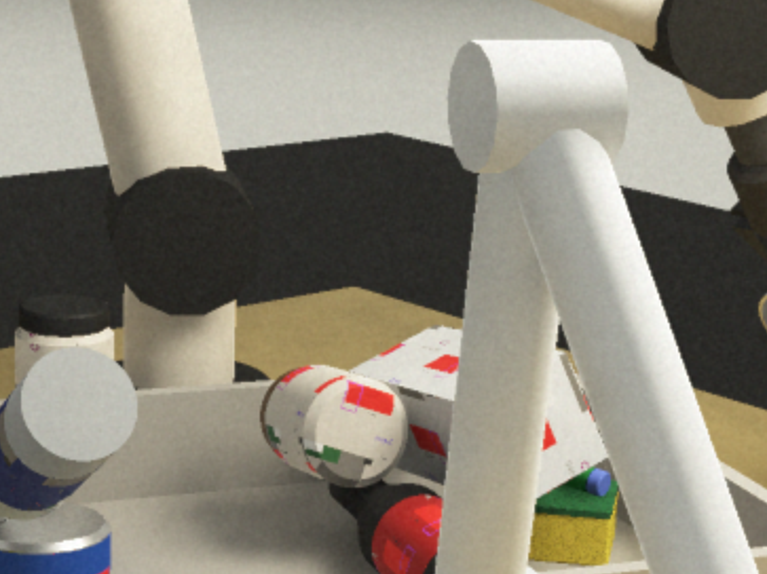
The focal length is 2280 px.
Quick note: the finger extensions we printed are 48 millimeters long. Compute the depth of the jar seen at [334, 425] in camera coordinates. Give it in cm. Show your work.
True size ≈ 6.6 cm
Edge pixels: (313, 473), (354, 373)
Size in pixels = √((354 - 313)² + (473 - 373)²) = 108 px
Distance from the camera = focal length × true size / size in pixels = 2280 × 6.6 / 108 = 139.3 cm
